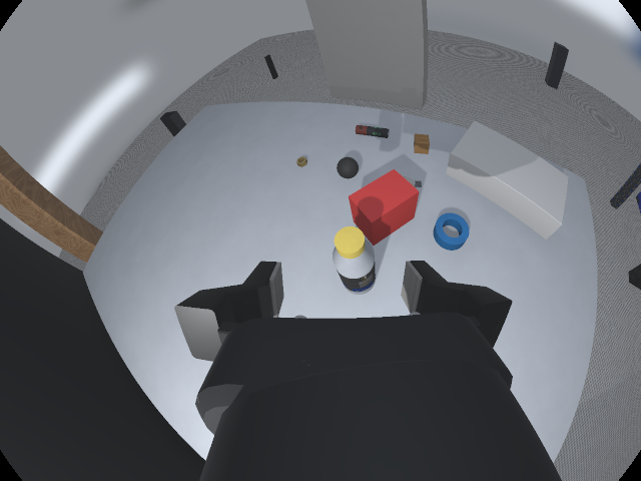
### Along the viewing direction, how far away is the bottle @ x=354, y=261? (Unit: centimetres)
The bottle @ x=354, y=261 sits about 24 centimeters away.

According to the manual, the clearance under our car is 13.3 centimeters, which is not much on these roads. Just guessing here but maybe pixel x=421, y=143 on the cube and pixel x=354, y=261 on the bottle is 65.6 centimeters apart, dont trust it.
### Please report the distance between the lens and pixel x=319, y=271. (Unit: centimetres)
35.7 centimeters or so.

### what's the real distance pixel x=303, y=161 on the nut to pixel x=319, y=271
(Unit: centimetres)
About 23.2 centimeters apart.

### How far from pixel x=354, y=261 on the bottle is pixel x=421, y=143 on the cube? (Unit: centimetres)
About 30.2 centimeters.

